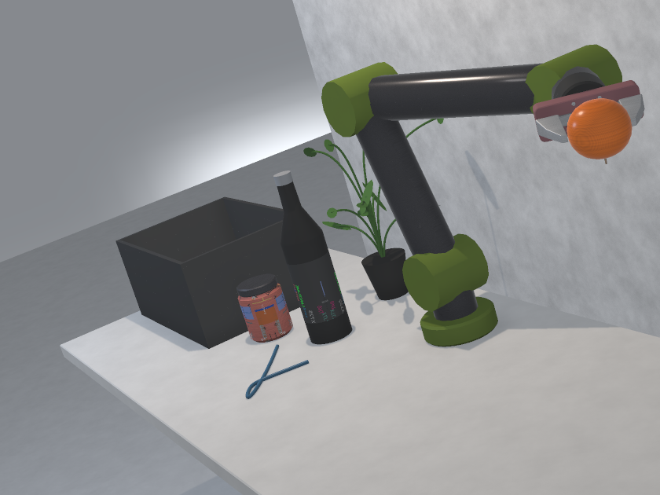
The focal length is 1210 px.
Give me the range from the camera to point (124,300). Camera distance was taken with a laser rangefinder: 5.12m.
5.12m
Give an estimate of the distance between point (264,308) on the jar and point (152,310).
0.41m
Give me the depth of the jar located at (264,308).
2.15m
